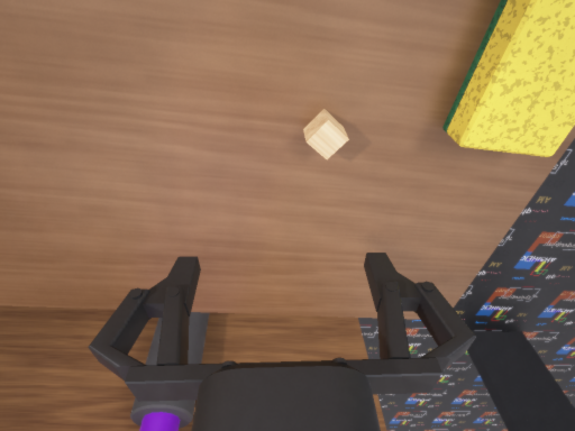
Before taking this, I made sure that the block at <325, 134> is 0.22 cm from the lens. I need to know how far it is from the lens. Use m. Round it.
0.22 cm can't be right. It looks like about 0.22 meters.

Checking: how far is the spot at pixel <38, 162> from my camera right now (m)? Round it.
0.24 meters.

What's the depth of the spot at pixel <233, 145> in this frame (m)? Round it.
0.24 meters.

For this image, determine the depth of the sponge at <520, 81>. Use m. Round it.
0.2 meters.

